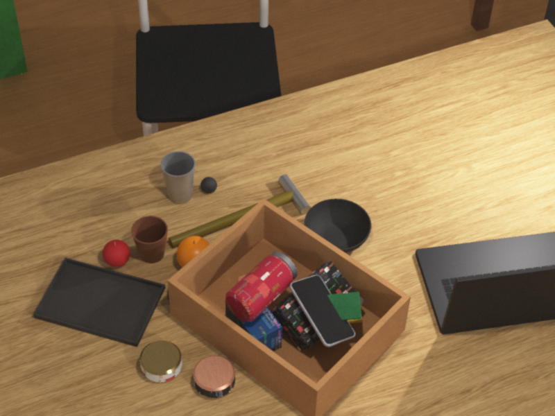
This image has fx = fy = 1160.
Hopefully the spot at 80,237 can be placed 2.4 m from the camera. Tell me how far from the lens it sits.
The camera is separated from the spot at 80,237 by 2.61 m.
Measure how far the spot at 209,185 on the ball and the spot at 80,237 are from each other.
A straight line from the spot at 209,185 on the ball to the spot at 80,237 would be 0.32 m long.
